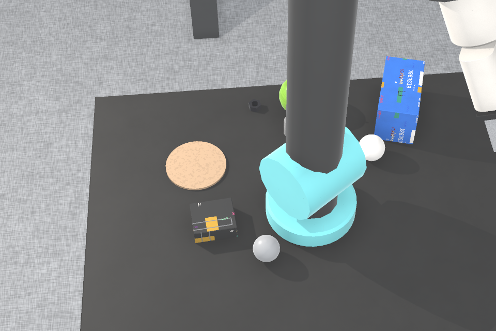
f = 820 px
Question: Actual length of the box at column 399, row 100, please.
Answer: 142 mm

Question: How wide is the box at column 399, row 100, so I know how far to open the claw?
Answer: 64 mm

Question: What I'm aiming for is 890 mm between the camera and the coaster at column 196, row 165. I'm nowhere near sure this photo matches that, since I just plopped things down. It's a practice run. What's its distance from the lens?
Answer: 1331 mm

